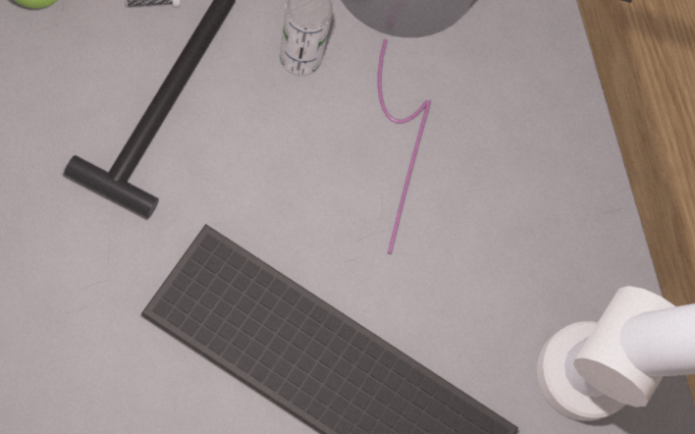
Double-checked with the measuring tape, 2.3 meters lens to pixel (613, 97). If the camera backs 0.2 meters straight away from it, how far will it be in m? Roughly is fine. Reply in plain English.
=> That would be 2.5 meters.
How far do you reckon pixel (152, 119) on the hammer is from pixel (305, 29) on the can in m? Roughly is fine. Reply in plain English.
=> Straight line: 0.2 meters.
